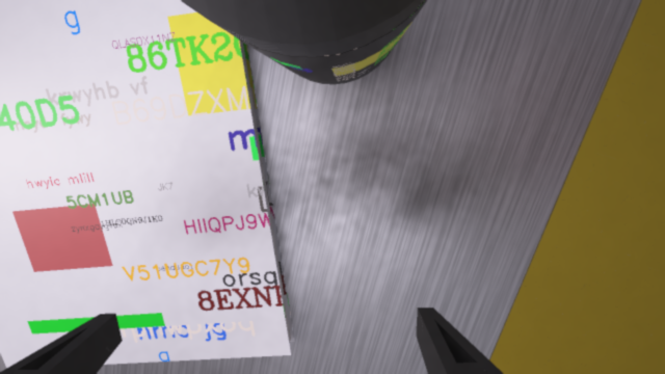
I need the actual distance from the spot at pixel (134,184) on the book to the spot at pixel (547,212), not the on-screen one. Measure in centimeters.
About 17.8 cm.

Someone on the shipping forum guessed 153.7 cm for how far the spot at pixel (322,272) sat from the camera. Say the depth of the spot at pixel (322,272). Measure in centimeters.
About 15.2 cm.

